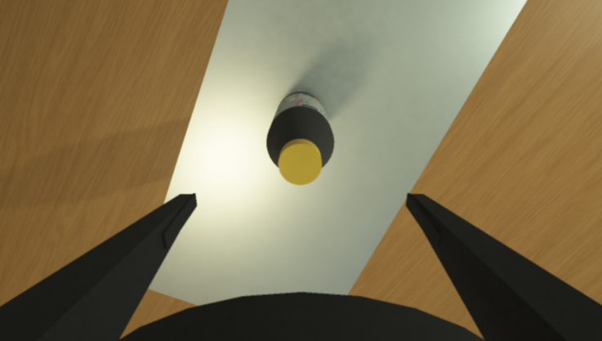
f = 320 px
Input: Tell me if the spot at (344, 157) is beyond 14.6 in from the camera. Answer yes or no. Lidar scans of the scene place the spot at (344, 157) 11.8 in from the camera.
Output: No.
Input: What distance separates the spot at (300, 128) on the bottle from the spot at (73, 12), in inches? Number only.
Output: 8.8
